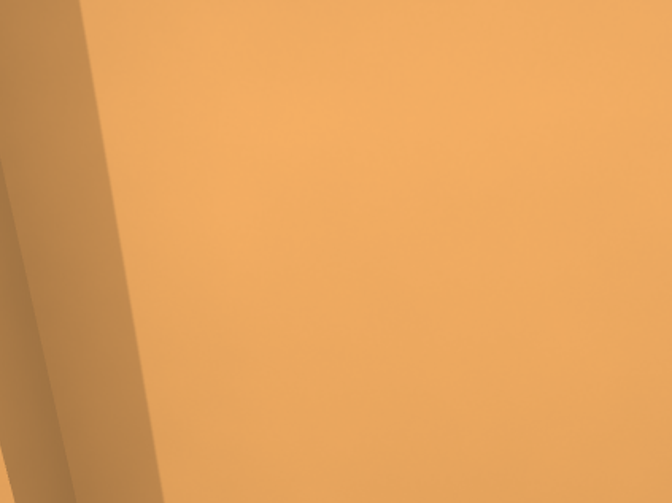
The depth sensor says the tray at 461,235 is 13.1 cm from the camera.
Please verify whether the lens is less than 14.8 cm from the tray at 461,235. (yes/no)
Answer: Yes.
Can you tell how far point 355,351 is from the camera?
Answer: The depth is 14 cm.
